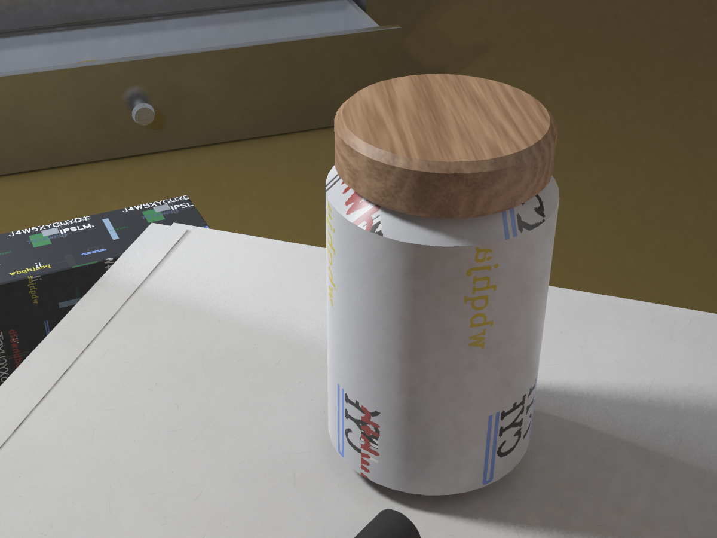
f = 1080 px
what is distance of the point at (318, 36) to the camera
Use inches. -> Approximately 54.2 inches
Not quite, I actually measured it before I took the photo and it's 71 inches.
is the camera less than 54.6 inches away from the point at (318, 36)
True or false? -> False
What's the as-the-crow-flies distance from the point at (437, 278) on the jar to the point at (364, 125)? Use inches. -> Approximately 2.1 inches
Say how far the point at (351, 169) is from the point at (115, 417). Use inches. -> Approximately 6.4 inches
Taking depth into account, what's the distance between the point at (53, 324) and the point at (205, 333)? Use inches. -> Approximately 16.7 inches
